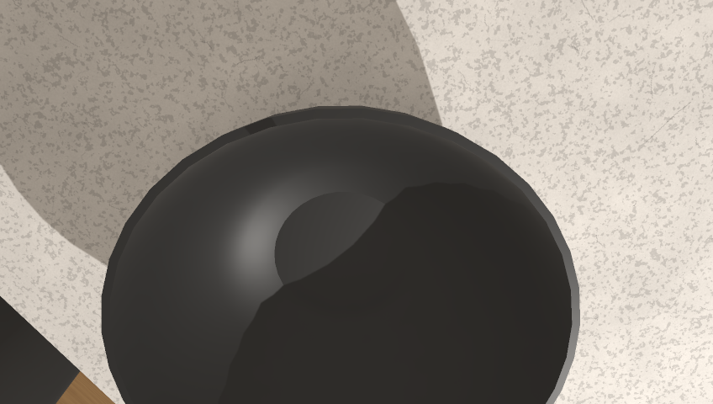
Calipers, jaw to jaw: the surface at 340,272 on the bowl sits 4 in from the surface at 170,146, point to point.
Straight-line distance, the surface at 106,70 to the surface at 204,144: 2 in.
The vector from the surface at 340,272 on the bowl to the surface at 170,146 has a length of 4 in.
